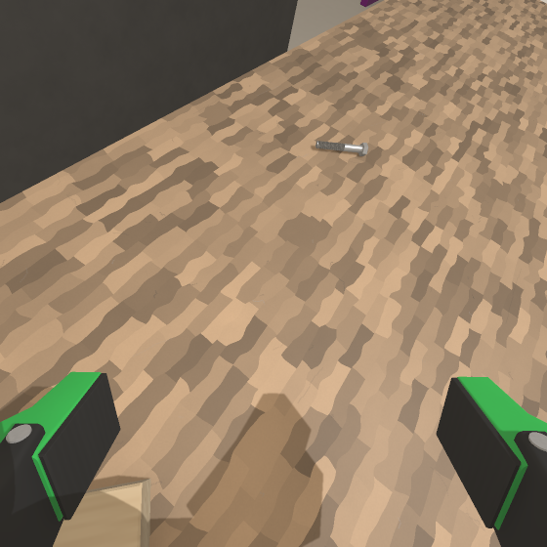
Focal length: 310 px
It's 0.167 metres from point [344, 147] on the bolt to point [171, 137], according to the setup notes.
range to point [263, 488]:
0.169 metres
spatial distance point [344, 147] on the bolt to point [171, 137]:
0.167 metres
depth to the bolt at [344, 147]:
0.316 metres
